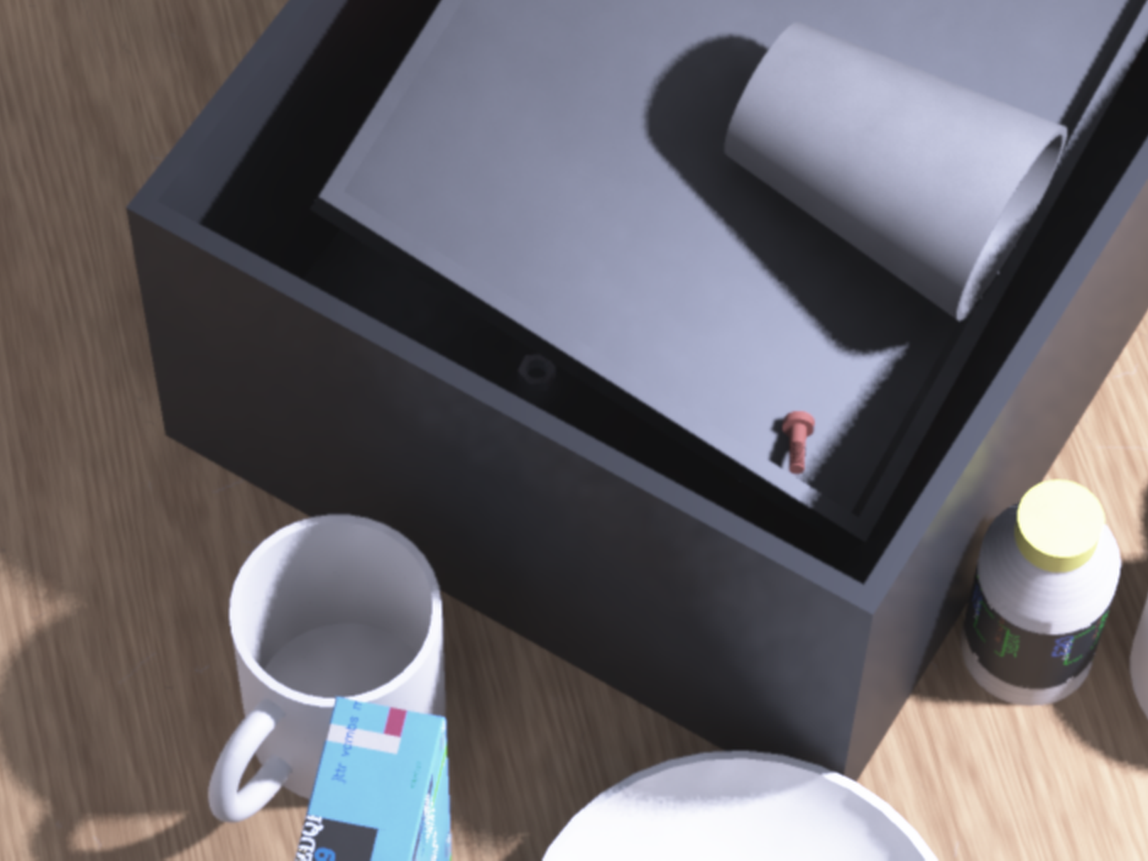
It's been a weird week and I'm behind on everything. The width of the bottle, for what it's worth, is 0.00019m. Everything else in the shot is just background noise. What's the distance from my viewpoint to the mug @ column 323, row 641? approximately 1.43m
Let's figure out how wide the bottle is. I think there's been a mix-up: it looks like 0.05m, not 0.00019m.
